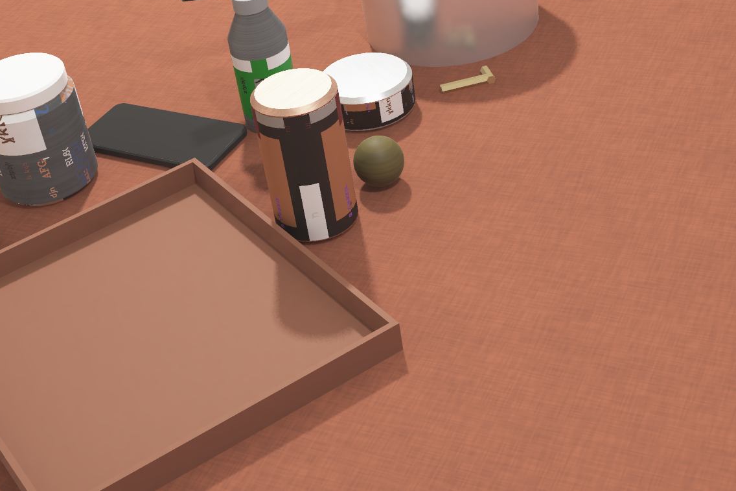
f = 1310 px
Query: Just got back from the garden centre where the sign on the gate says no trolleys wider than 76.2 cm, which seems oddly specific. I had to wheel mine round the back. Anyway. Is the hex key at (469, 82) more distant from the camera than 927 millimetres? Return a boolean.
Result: True
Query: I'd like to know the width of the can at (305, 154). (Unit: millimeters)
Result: 64
